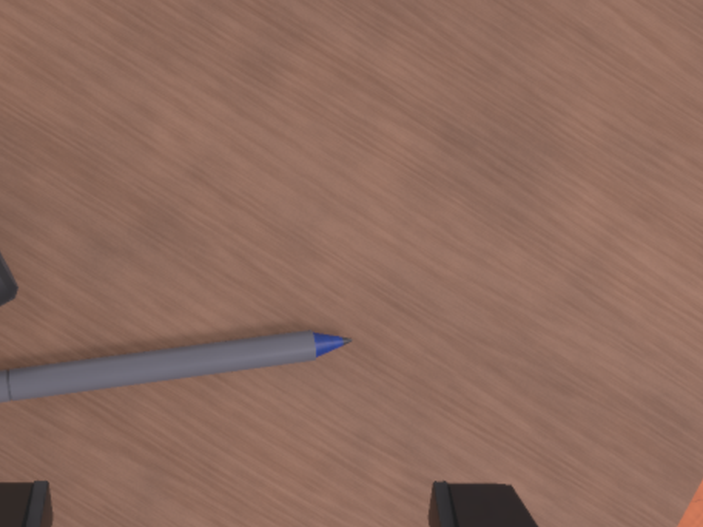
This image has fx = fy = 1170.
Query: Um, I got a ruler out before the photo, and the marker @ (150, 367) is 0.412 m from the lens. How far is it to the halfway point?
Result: 0.206 m
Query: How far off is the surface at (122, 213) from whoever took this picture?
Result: 0.423 m
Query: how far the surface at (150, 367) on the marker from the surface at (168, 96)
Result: 0.1 m
